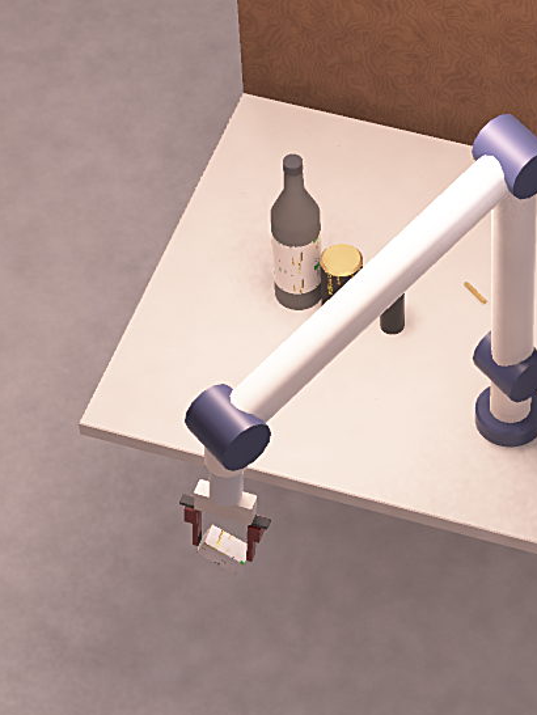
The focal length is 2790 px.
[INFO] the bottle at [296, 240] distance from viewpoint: 13.9 feet
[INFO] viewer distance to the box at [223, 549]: 12.8 feet
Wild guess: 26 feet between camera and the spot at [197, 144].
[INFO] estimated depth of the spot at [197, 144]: 18.6 feet
